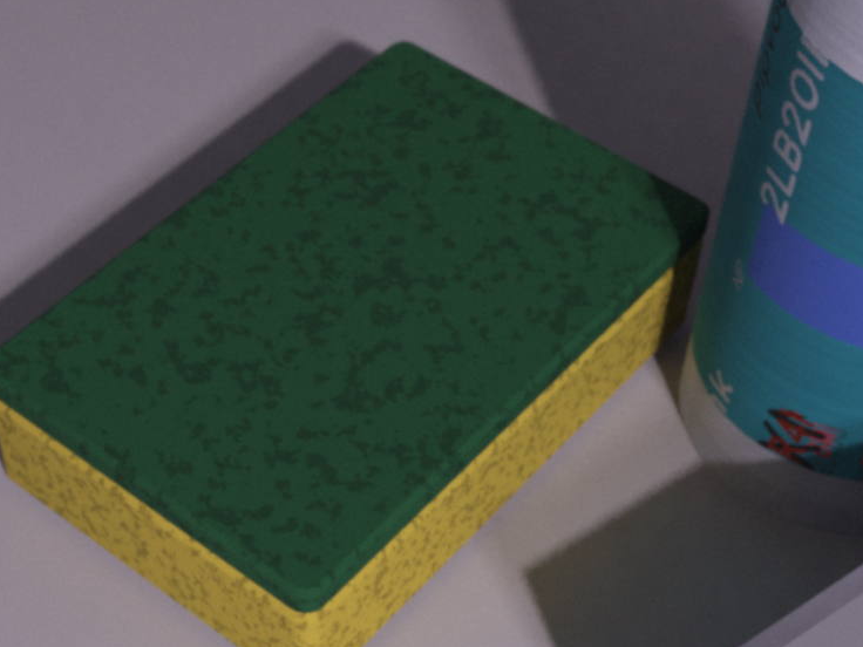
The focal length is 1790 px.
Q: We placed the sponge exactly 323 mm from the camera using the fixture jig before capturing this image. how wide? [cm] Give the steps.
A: Depth = 32.3 cm (given)
Edges: (204, 188), (512, 495)
Apparent size = √((512 − 204)² + (495 − 188)²) = 435 px
Real size = depth × apparent size / focal length = 32.3 × 435 / 1790 = 7.8 cm
